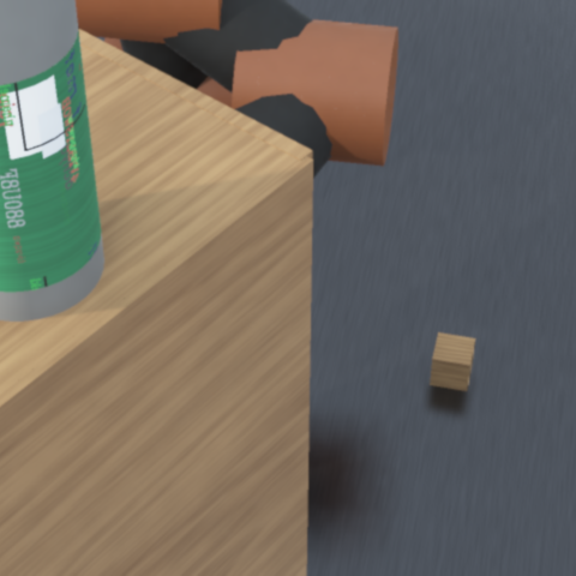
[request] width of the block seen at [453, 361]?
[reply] 0.03 meters
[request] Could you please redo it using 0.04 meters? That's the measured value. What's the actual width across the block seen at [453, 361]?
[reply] 0.04 meters
